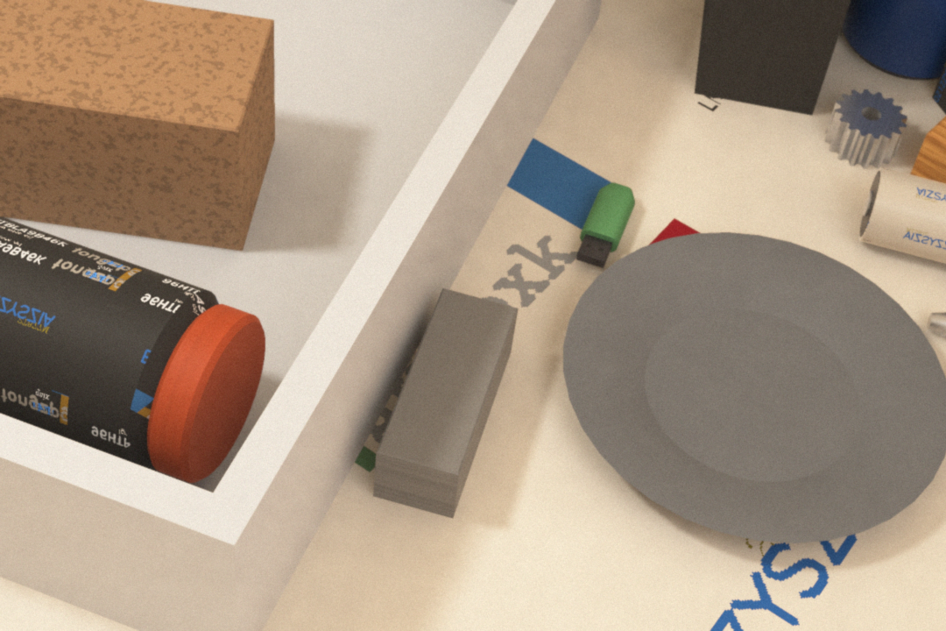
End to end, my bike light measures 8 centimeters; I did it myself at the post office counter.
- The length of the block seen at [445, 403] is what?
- about 8.5 centimeters
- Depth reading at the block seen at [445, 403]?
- about 55.7 centimeters
